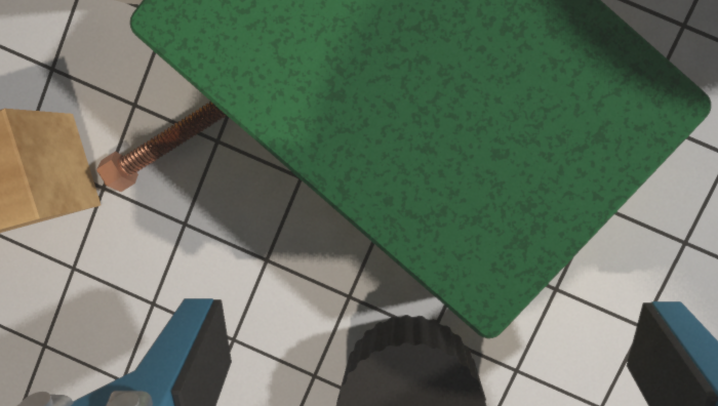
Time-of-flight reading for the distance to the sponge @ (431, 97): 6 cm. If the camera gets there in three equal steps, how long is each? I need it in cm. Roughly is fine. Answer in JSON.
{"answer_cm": 2}
